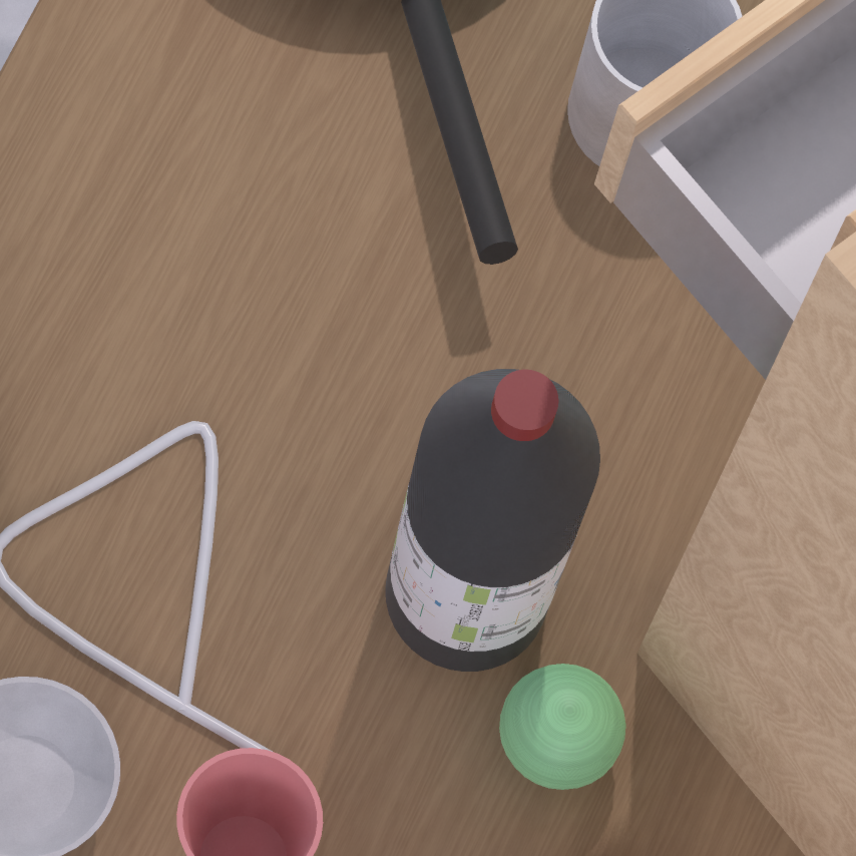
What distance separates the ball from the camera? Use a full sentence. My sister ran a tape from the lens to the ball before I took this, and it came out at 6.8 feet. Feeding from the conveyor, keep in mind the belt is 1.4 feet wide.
Seen from the camera, the ball lies at a depth of 6.8 feet.
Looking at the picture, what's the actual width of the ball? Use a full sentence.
In reality, the ball is 0.2 feet wide.
